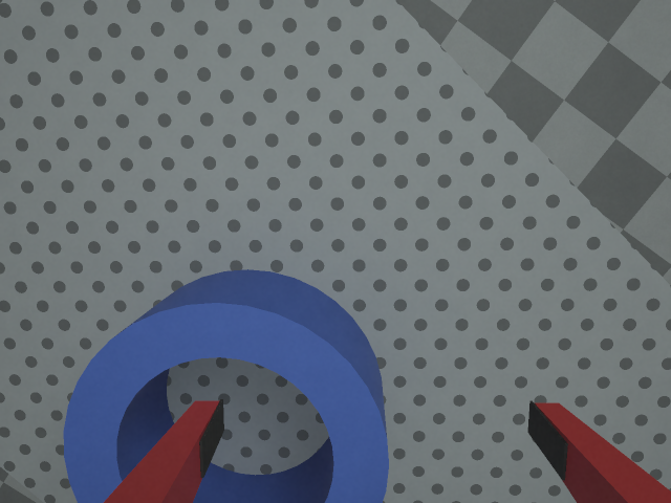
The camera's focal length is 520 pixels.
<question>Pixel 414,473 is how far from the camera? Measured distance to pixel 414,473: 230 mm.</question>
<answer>230 mm.</answer>
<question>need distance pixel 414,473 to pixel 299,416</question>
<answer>57 mm.</answer>
